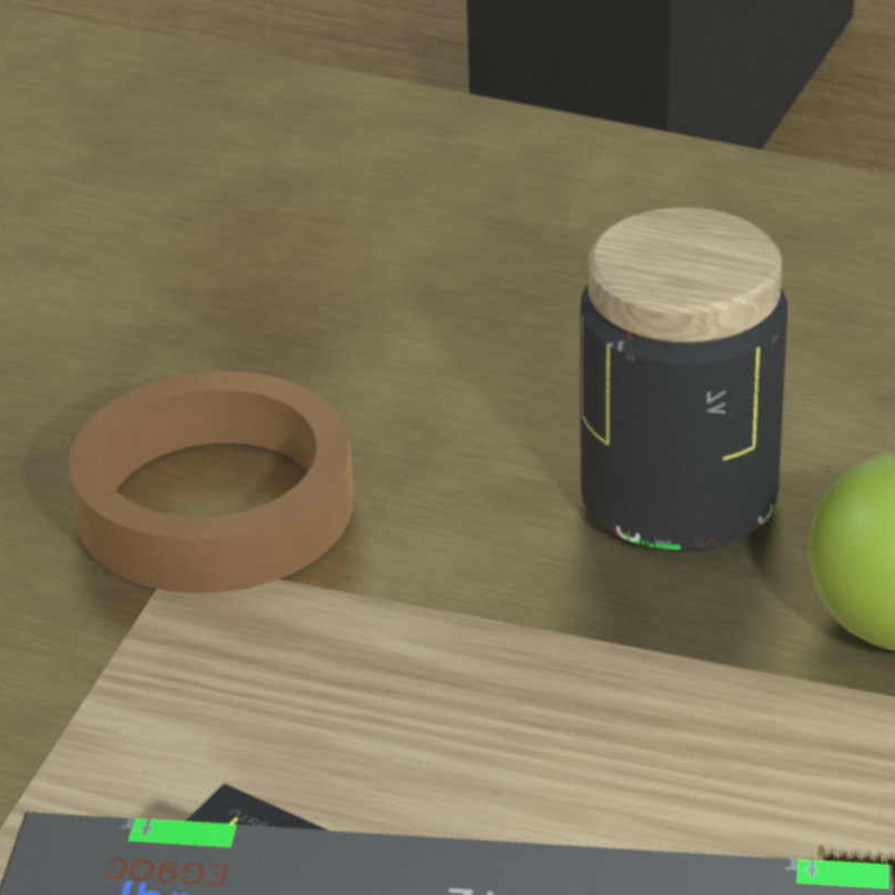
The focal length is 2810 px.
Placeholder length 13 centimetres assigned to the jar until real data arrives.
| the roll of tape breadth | 9.7 centimetres. |
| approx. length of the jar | 11.8 centimetres. |
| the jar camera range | 92.7 centimetres. |
